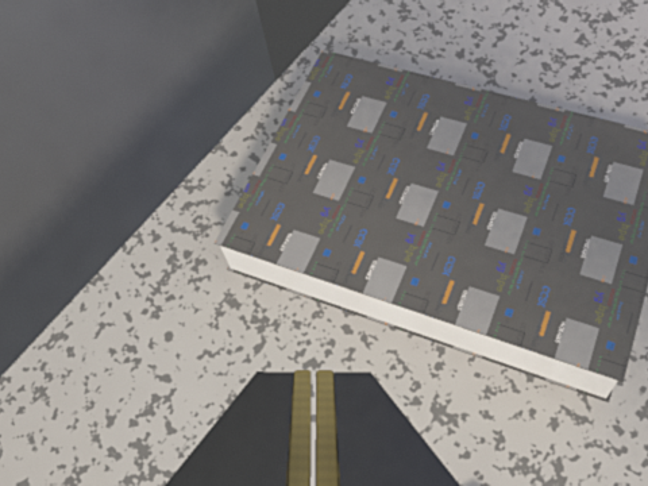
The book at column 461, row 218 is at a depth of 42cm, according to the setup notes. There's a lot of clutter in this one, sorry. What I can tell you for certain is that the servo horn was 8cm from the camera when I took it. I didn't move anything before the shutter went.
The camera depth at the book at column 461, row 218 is 42cm.
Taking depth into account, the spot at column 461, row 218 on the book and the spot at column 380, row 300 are 7cm apart.
